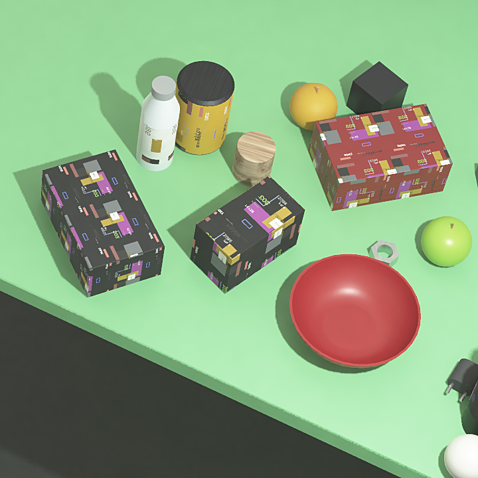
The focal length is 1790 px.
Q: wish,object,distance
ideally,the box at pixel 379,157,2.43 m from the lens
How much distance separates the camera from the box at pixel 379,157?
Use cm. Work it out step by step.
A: Physical size ≈ 17.0 cm
Endpoints: (314, 168), (444, 144)
Size in the image = √((444 − 314)² + (168 − 144)²) = 132 px
Depth = focal length × physical size ÷ size in the image = 1790 × 17.0 ÷ 132 = 230.5 cm
